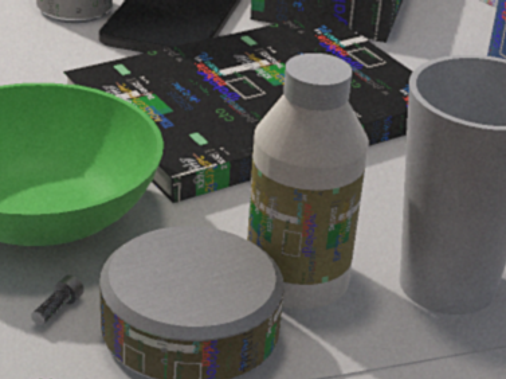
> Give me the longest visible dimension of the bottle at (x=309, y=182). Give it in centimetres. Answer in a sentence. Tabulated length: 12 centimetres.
The overall length of the bottle at (x=309, y=182) works out to 12 centimetres.
